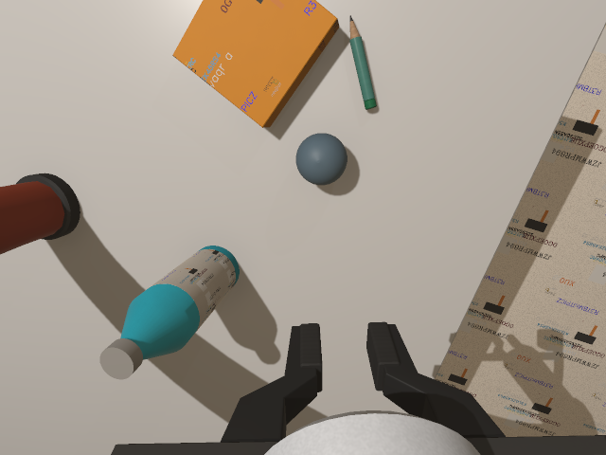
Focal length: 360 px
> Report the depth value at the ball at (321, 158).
About 37.1 centimeters.
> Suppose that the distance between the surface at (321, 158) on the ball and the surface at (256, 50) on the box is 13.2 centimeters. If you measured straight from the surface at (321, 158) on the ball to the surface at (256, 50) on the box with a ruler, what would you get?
13.2 centimeters, as you mentioned.
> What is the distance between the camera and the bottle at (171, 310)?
33.7 centimeters from the camera.
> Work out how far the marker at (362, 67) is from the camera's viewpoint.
The depth is 38.3 centimeters.
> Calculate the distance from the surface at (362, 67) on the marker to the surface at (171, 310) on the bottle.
Straight line: 31.2 centimeters.
